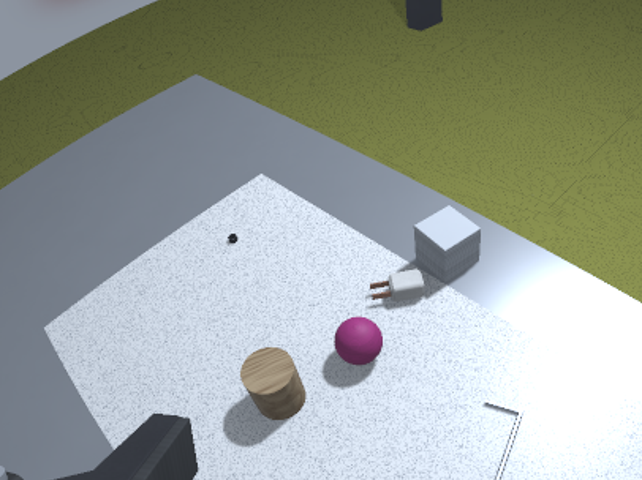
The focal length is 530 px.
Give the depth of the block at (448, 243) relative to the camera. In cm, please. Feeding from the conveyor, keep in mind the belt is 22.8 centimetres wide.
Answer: The block at (448, 243) has a depth from the camera of 45.1 centimetres.
